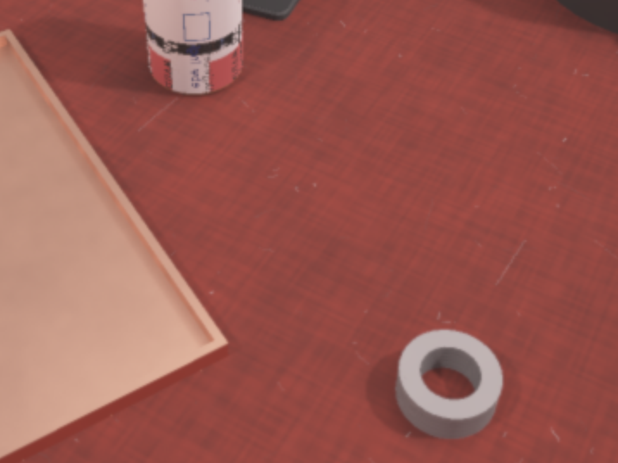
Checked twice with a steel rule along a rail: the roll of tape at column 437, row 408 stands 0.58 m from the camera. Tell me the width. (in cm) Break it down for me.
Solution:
Distance = 58.0 cm (given)
Endpoints: (399, 372), (498, 396)
Size in the image = √((498 - 399)² + (396 - 372)²) = 102 px
Focal length ≈ 990 px
Physical size = distance × size in the image / focal length = 58.0 × 102 / 990 = 6.0 cm
